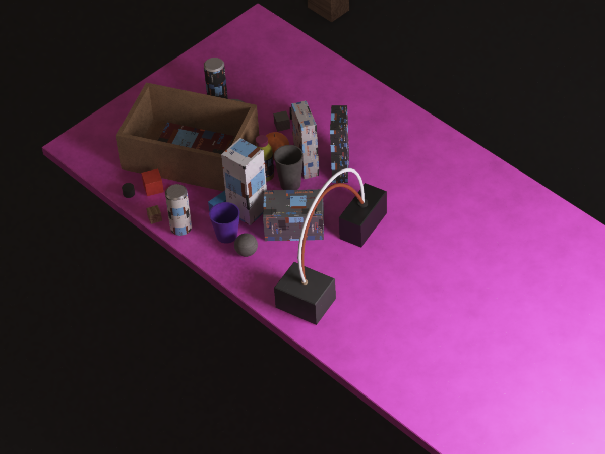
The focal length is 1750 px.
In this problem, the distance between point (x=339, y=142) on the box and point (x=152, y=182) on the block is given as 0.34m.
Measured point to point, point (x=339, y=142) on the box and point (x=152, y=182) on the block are 0.34m apart.
